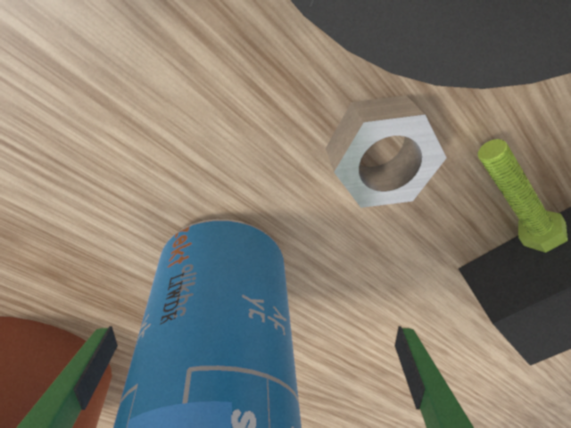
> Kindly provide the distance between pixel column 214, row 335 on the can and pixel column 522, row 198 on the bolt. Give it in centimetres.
approximately 12.2 centimetres
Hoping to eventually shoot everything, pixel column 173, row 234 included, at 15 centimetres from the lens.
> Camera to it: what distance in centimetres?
approximately 14.6 centimetres
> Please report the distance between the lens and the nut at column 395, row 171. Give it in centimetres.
approximately 13.1 centimetres
